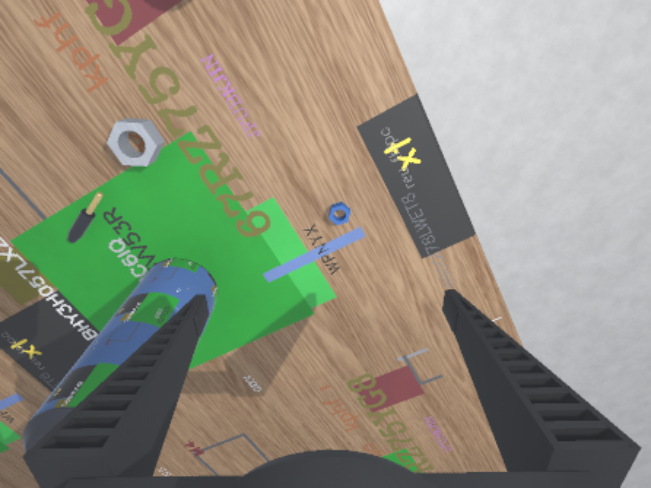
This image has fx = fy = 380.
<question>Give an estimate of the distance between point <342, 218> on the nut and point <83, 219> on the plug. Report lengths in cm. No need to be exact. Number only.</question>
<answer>17</answer>
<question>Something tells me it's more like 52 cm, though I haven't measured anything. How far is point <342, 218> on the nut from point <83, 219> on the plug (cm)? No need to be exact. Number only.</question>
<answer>17</answer>
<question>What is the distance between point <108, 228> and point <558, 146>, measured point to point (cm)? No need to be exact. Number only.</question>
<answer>127</answer>
